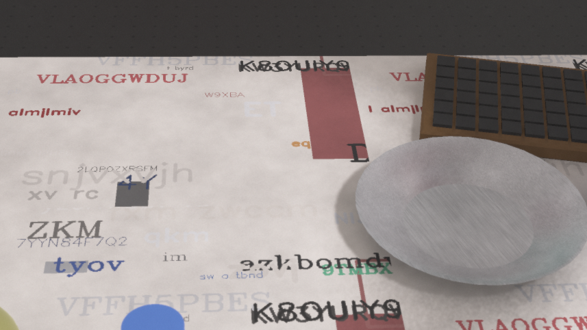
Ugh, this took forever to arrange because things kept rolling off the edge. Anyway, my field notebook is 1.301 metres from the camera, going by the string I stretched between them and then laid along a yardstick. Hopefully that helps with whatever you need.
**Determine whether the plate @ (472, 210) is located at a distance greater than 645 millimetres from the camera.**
yes

